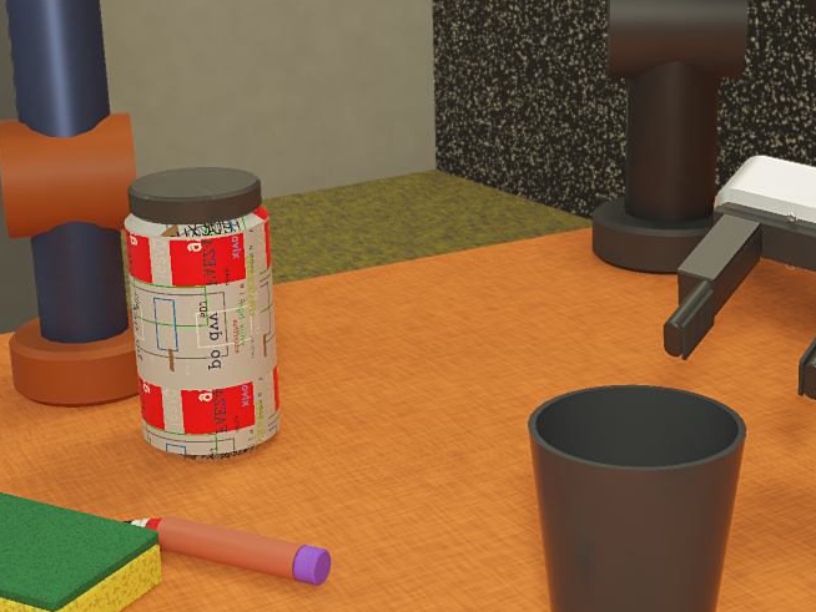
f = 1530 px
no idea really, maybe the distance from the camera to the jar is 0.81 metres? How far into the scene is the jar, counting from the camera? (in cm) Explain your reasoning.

Physical size ≈ 16.0 cm
Edges: (193, 167), (210, 459)
Apparent size = √((210 - 193)² + (459 - 167)²) = 292 px
Depth = focal length · physical size / apparent size = 1530 · 16.0 / 292 = 83.8 cm
